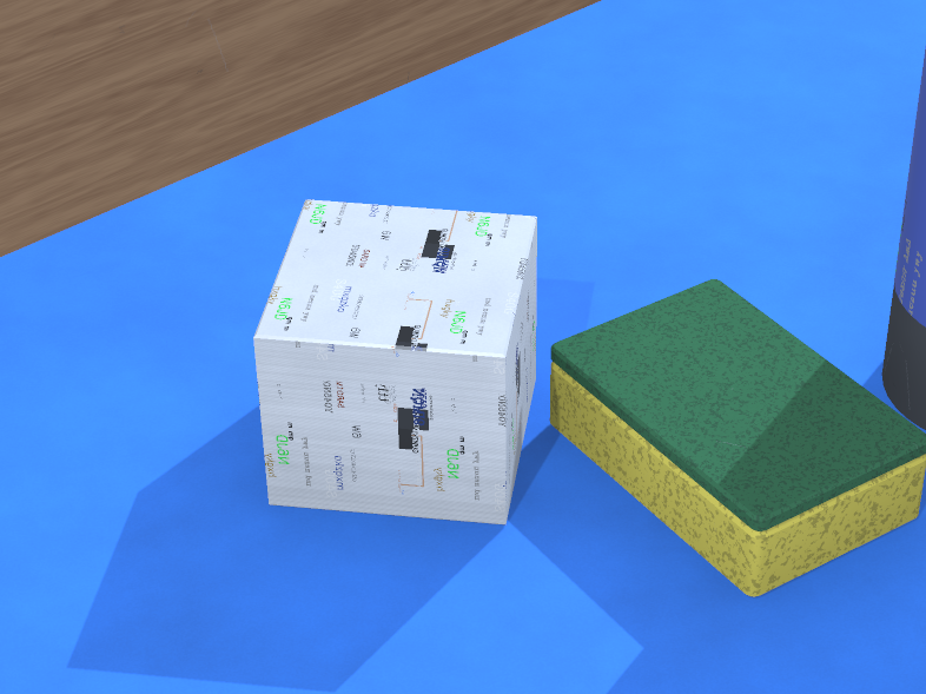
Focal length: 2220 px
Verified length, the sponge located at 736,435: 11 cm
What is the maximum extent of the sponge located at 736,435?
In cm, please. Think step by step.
Real size ≈ 11.0 cm (your figure)
So the length is 11.0 cm.
